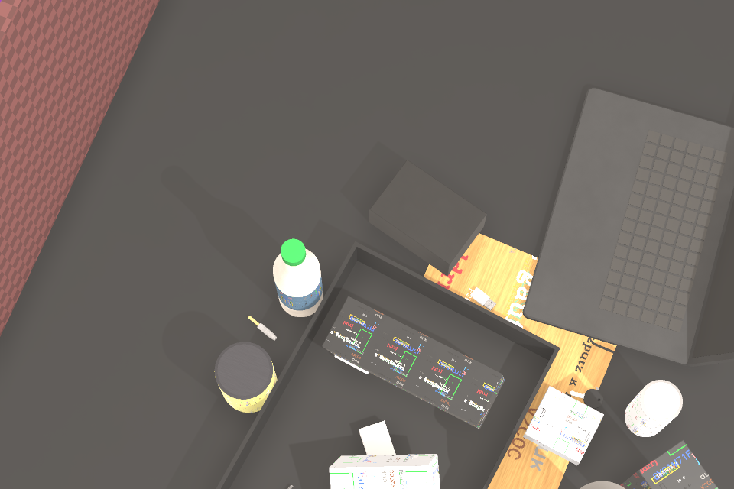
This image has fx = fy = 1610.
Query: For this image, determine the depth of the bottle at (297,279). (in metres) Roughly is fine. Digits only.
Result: 2
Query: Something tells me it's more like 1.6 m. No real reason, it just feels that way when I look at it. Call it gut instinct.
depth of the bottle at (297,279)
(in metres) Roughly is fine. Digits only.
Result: 2
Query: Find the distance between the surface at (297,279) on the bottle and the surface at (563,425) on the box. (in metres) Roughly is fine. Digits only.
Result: 0.4
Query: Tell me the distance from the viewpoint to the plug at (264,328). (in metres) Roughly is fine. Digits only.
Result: 2.1
